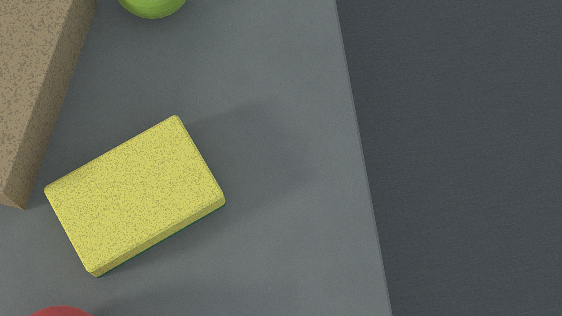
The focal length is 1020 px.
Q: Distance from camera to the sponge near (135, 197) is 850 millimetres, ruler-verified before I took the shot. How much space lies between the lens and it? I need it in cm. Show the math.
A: Depth: about 85.0 cm (from the question)
So the depth is 85.0 cm.
